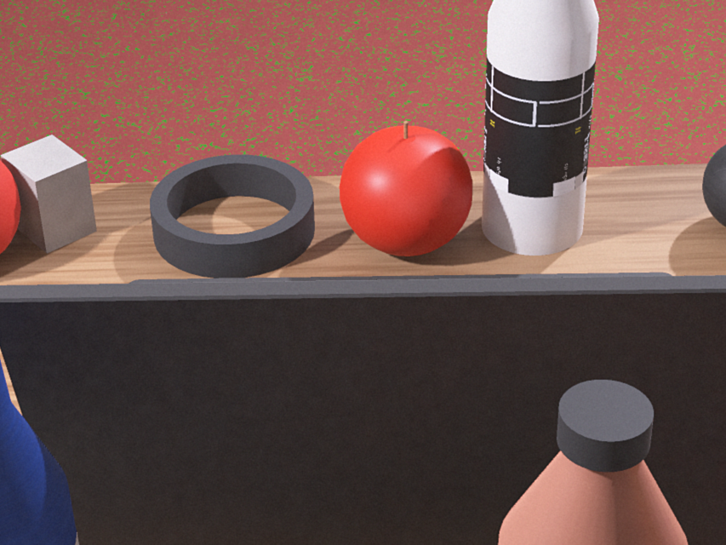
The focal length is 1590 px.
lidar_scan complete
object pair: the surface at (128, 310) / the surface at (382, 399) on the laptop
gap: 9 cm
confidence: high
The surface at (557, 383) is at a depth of 51 cm.
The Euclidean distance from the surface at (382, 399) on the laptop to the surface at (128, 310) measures 9 cm.
